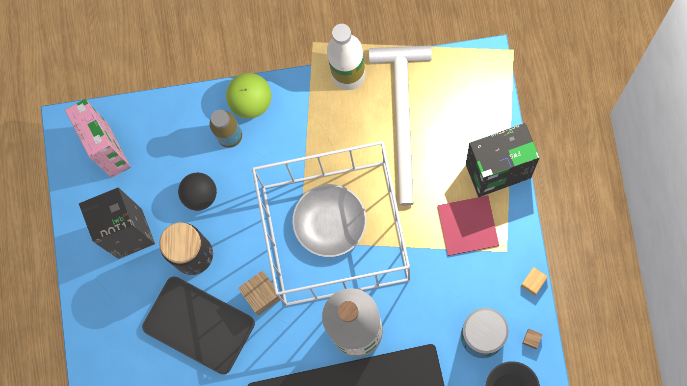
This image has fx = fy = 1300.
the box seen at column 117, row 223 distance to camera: 209 cm
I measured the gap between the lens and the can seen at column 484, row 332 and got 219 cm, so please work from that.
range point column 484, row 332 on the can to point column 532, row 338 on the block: 12 cm
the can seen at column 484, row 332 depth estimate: 219 cm
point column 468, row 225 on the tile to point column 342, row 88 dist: 35 cm
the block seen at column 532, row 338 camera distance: 227 cm
